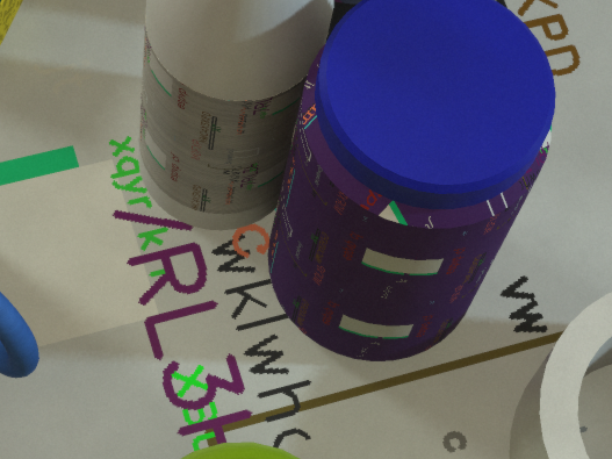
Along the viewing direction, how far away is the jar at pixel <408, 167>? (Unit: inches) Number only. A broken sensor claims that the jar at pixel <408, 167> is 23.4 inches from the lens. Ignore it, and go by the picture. 20.5
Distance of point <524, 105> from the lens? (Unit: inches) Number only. 21
